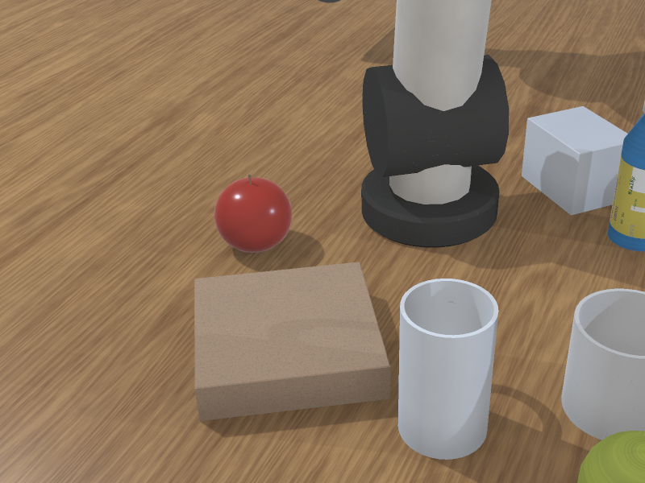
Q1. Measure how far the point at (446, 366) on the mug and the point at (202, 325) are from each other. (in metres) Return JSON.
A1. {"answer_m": 0.228}

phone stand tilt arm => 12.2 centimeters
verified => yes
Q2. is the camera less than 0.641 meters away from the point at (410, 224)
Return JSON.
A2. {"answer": false}

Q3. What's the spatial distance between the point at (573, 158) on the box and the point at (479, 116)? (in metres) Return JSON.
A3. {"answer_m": 0.13}

